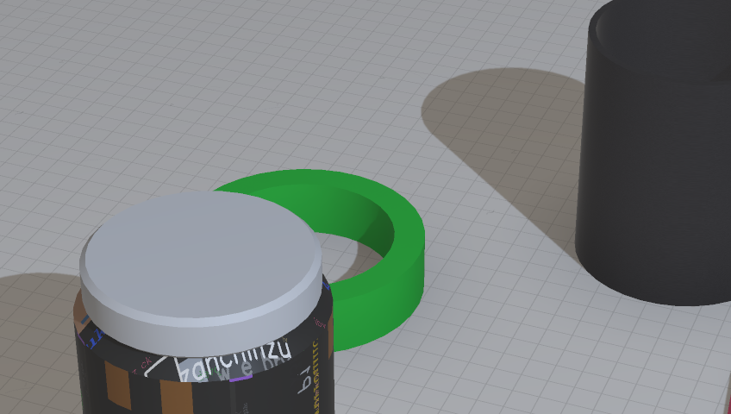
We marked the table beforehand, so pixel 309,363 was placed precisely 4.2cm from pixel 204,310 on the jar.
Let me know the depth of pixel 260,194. 83.3cm
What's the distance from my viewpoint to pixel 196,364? 60.1cm
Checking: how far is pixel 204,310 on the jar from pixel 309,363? 4.2cm
